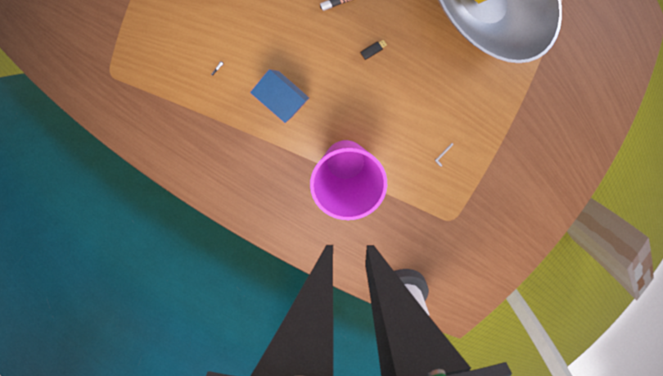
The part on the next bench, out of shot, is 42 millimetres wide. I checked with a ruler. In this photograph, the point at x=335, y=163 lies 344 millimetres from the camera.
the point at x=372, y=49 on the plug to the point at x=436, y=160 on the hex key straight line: 163 millimetres
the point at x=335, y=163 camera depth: 344 millimetres
